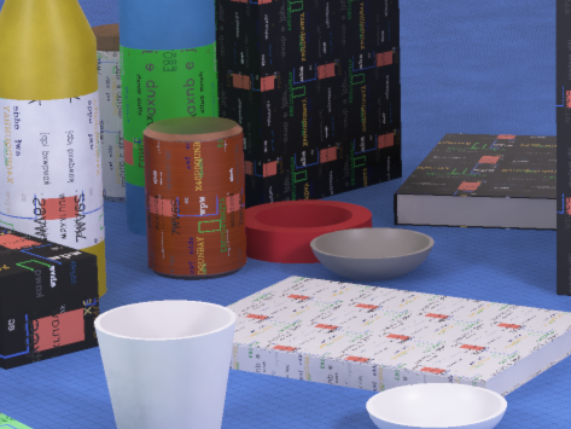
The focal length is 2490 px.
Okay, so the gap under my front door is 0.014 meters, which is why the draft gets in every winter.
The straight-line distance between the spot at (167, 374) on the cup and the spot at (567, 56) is 0.44 meters.
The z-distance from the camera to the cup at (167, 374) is 1.45 meters.
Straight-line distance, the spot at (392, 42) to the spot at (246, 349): 0.56 meters.
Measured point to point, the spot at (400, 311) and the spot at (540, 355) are 0.12 meters apart.
